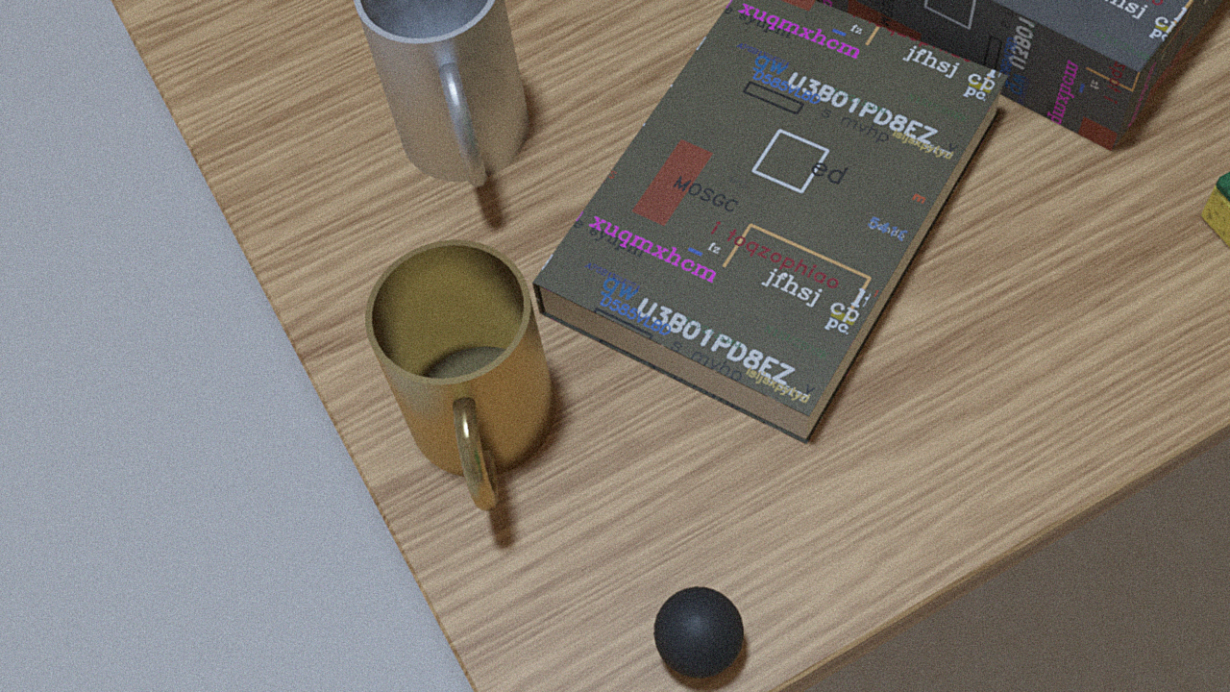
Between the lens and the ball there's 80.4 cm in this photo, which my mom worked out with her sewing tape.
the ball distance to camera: 80.4 cm
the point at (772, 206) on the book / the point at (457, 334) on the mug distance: 21.3 cm
